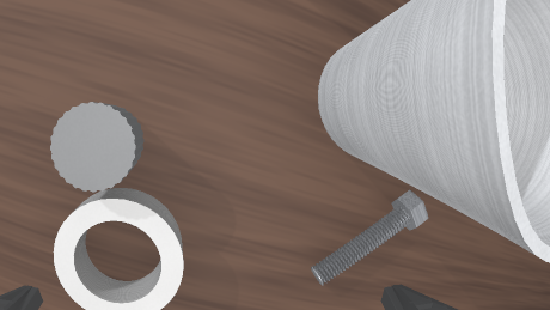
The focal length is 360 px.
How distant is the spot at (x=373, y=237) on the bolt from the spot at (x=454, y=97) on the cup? 100 mm
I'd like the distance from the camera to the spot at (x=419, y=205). 148 mm
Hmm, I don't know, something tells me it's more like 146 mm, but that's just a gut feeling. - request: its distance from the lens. 148 mm
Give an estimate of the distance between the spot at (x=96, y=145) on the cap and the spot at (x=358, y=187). 108 mm
